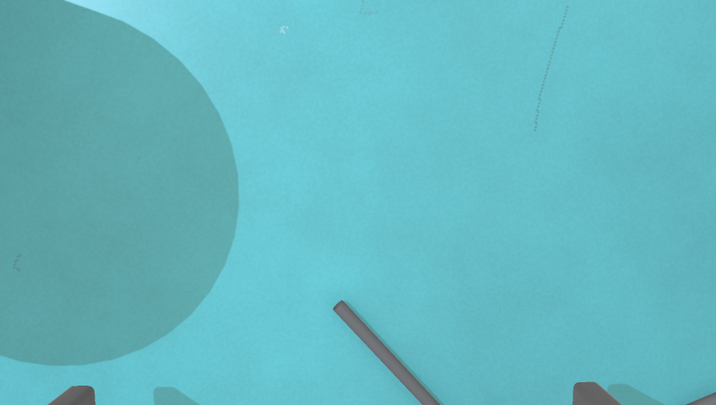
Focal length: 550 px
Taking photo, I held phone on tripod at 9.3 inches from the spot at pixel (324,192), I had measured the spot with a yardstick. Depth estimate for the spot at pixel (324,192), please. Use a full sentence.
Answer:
The distance between the lens and the spot at pixel (324,192) is 9.3 inches.
